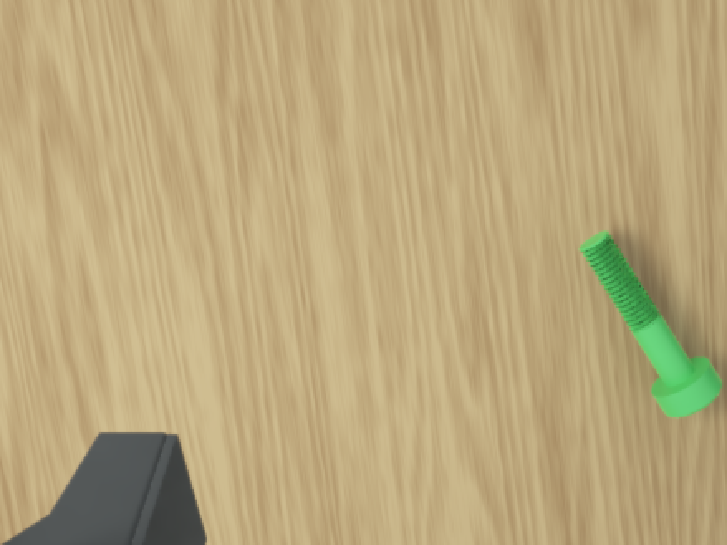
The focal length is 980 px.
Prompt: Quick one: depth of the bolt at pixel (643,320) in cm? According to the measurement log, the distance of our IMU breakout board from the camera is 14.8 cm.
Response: That's 26.8 cm.

